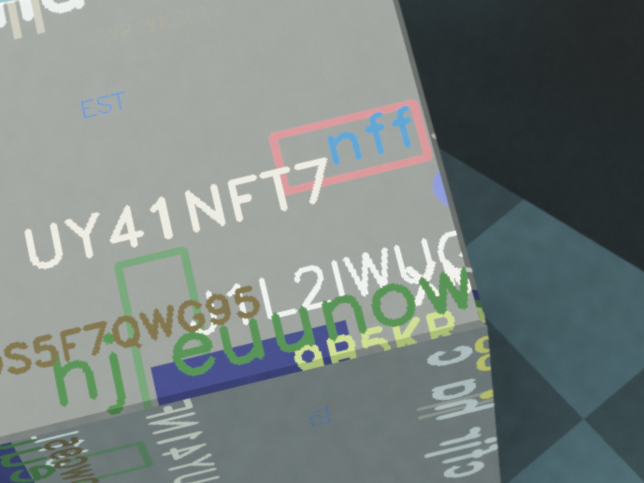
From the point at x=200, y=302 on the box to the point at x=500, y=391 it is 138 millimeters.
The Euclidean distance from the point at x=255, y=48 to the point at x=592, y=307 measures 137 millimeters.
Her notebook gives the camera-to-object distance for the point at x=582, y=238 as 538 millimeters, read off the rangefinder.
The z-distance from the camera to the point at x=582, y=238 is 538 millimeters.
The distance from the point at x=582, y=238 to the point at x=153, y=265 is 167 millimeters.
